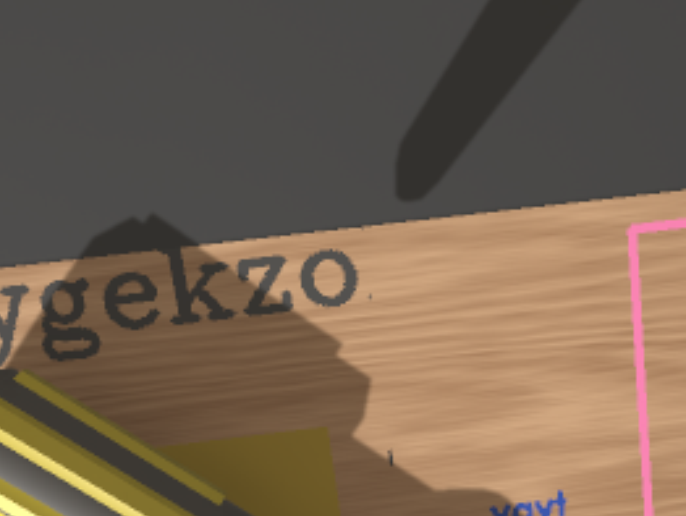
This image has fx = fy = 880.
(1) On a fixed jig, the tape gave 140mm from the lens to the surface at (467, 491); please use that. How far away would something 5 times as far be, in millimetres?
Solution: 700
